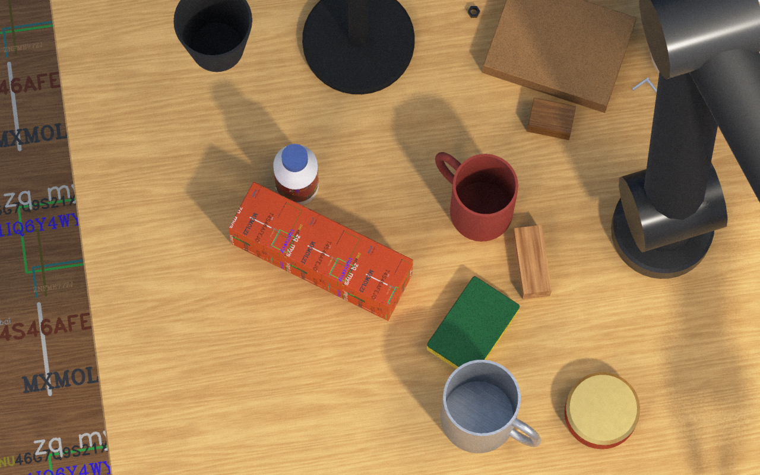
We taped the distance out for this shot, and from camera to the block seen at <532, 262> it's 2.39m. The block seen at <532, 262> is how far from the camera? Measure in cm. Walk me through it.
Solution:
Distance = 239.0 cm (as stated)
There's nothing to calculate: the depth is 239.0 cm.
